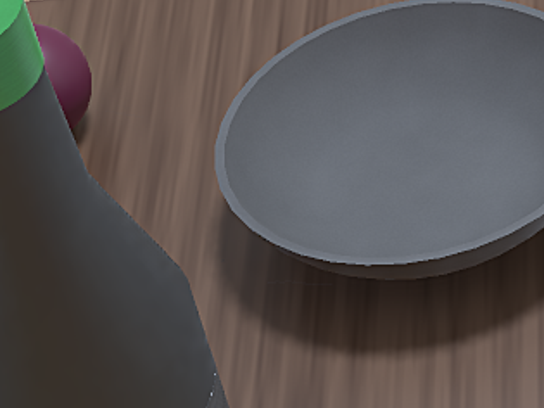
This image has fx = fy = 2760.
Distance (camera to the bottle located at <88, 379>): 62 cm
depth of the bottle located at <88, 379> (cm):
62
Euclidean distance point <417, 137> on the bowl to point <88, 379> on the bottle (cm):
28
